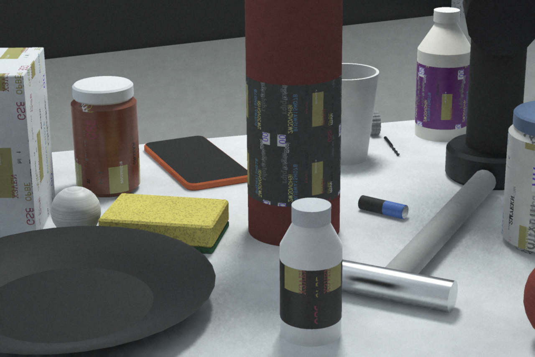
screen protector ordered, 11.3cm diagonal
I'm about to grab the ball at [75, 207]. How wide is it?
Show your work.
Depth ≈ 107.1 cm
Edges: (51, 207), (100, 205)
Span in the image = sqrt((100 - 51)^2 + (207 - 205)^2) = 49 px
Focal length ≈ 1140 px
True span = depth * span in the image / focal length = 107.1 * 49 / 1140 = 4.6 cm
